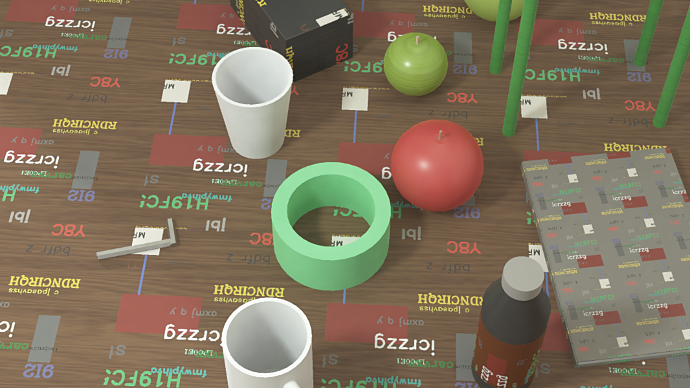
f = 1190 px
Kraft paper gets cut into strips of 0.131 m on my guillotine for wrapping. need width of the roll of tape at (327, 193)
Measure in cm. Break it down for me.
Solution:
Distance from the camera ≈ 101.2 cm
Edge pixels: (272, 226), (389, 226)
Span in pixels = 389 - 272 = 117 px
Real span = distance from the camera · span in pixels / focal length = 101.2 · 117 / 1190 = 9.9 cm
